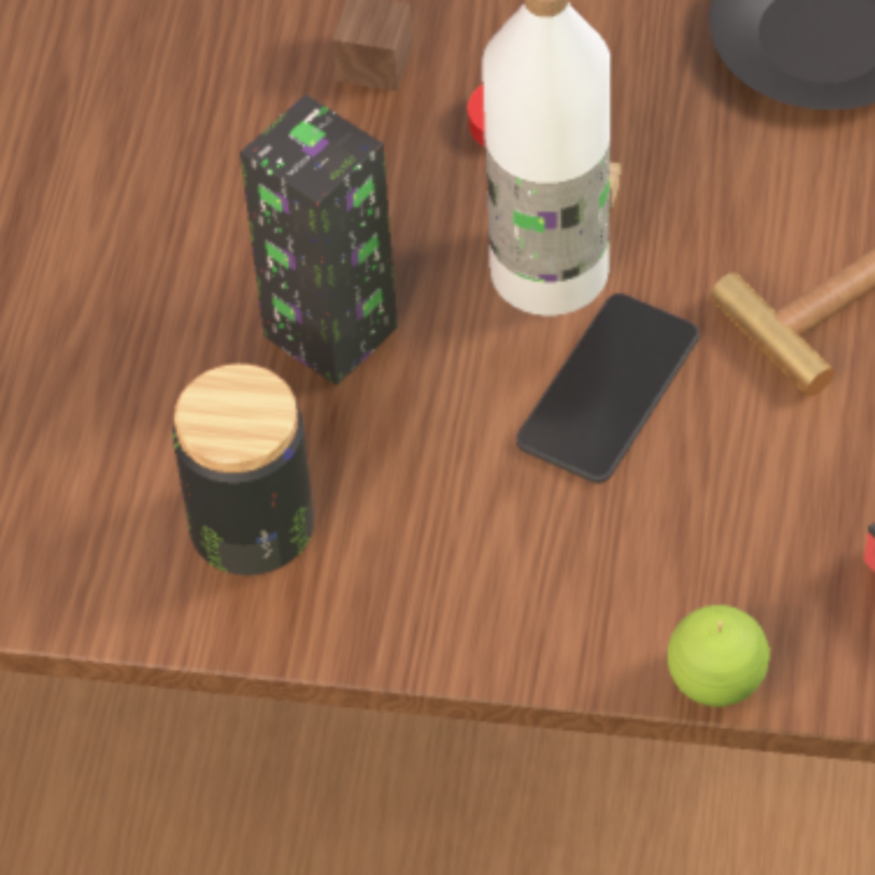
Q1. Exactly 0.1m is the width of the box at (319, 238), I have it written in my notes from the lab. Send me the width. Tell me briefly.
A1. The span of the box at (319, 238) from edge to edge is 0.1m.

